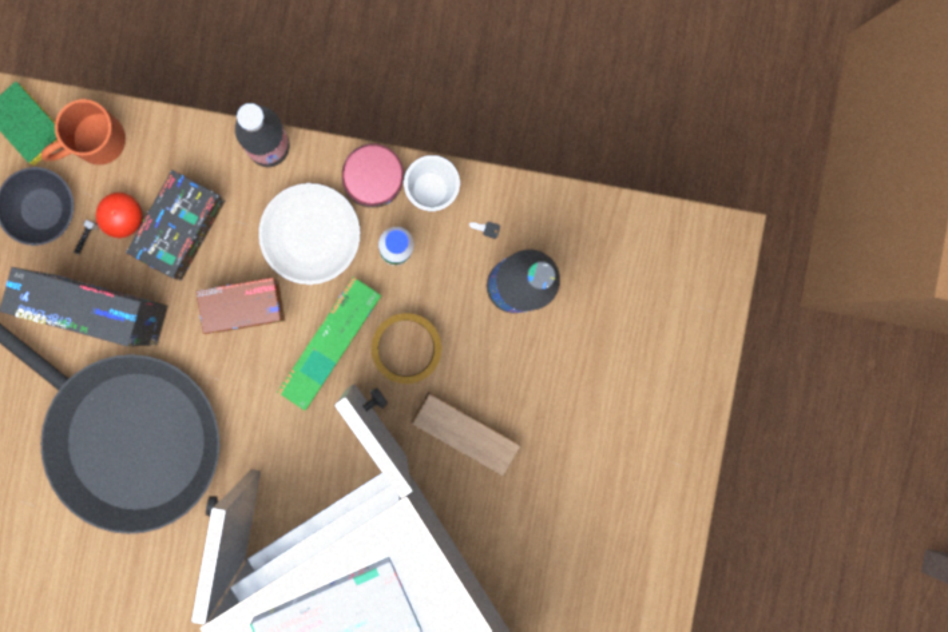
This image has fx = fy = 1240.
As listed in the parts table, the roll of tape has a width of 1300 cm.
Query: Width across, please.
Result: About 10 cm, going by the photo. Is 1300 cm a typo?
